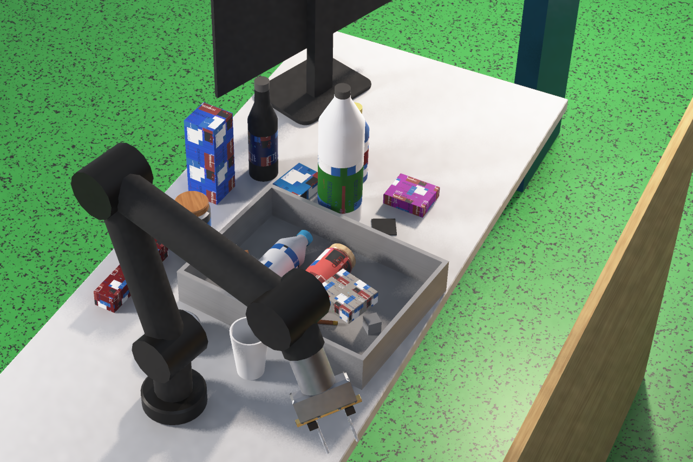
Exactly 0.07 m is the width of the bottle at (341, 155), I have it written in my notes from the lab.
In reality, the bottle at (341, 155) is 0.07 m wide.
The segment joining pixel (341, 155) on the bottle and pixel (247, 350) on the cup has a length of 0.37 m.
